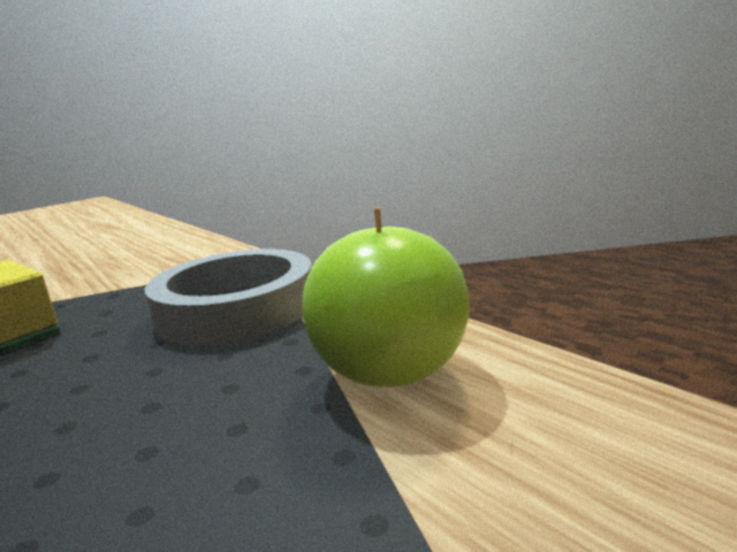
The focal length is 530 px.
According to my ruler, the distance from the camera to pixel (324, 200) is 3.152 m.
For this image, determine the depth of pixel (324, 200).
3.152 m

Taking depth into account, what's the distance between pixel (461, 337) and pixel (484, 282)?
approximately 2.819 m

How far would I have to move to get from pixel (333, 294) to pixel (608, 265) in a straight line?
approximately 3.177 m

